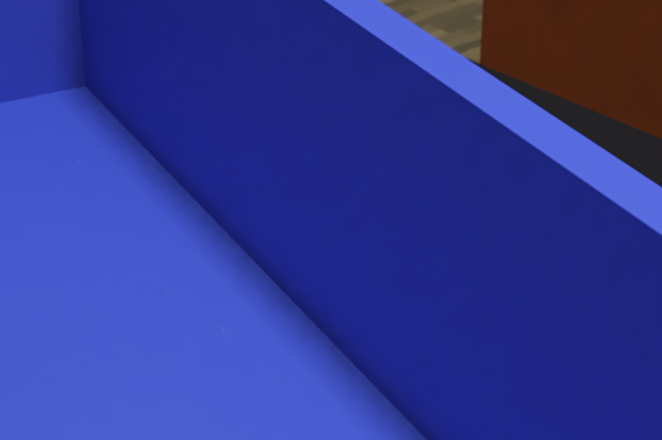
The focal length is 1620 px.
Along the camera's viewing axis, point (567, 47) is 77 cm out.
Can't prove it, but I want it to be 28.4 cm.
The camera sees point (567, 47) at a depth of 77 cm.
